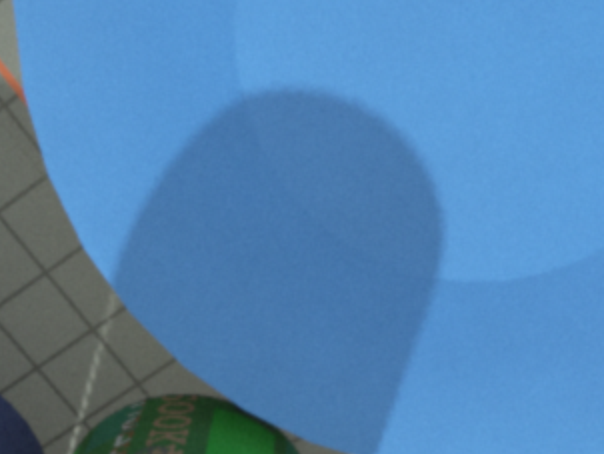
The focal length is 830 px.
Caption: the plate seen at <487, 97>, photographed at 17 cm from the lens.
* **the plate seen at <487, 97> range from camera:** 17 cm.
